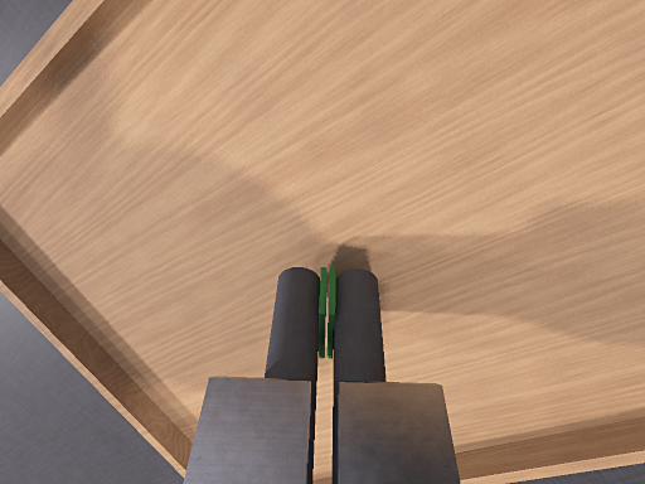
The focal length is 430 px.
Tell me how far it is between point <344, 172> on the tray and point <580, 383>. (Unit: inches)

about 4.1 inches

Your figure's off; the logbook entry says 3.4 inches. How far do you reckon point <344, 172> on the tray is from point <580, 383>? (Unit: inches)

3.4 inches

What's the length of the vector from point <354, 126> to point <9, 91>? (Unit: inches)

about 3.4 inches

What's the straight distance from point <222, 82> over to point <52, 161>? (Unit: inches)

about 2.5 inches

